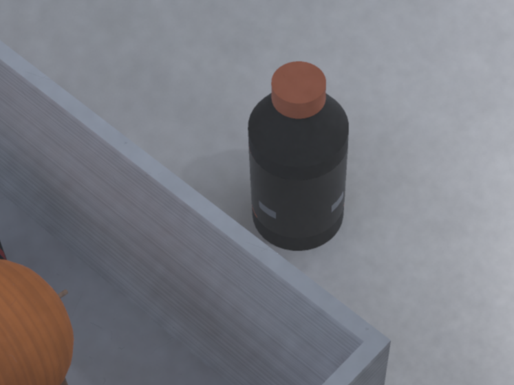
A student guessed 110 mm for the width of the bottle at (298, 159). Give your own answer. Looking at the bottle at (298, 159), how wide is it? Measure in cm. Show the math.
Depth ≈ 67.8 cm
Edges: (249, 156), (347, 156)
Size in the image = 347 - 249 = 98 px
Focal length ≈ 1180 px
Physical size = depth × size in the image / focal length = 67.8 × 98 / 1180 = 5.6 cm
